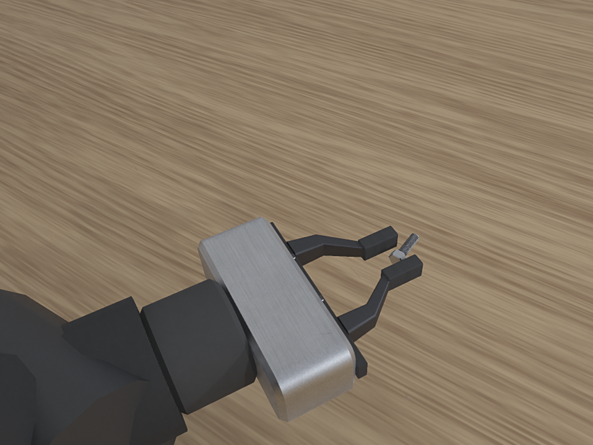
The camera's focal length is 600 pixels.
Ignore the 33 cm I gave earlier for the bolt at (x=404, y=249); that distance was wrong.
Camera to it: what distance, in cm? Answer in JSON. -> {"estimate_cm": 36.3}
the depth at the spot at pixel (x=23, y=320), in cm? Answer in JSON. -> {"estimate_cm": 30.1}
